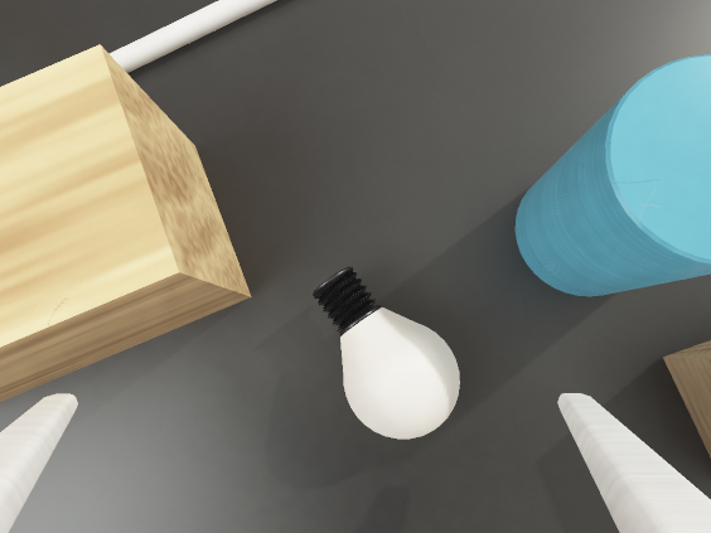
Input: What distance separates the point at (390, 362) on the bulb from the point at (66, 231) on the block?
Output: 6.5cm.
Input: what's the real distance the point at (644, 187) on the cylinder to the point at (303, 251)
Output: 7.9cm.
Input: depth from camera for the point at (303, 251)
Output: 12.7cm.
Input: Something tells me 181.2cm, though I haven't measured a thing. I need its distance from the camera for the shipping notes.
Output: 12.7cm.
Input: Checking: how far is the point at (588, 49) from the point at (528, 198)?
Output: 5cm.
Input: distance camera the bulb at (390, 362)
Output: 9.7cm.
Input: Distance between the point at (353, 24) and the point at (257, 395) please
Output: 10.6cm.
